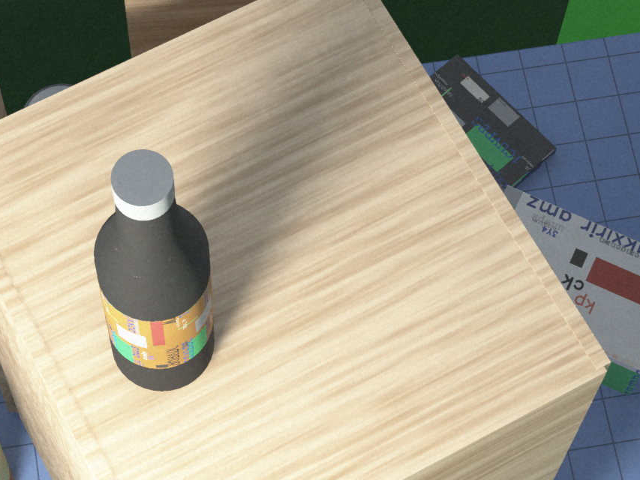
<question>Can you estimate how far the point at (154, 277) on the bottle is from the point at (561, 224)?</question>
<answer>Estimated: 750 mm.</answer>
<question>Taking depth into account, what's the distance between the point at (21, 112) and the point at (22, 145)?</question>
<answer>~22 mm</answer>
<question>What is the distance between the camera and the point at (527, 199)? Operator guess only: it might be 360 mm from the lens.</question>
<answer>About 1711 mm from the camera.</answer>
